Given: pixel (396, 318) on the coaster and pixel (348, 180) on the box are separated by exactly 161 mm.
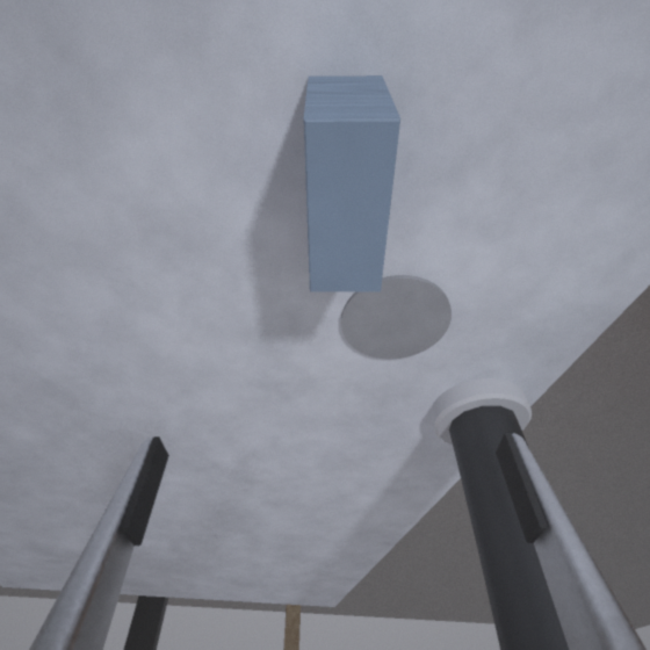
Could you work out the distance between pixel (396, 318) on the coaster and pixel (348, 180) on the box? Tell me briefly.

I get 161 mm.

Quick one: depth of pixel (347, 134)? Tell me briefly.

The camera is 162 mm from pixel (347, 134).

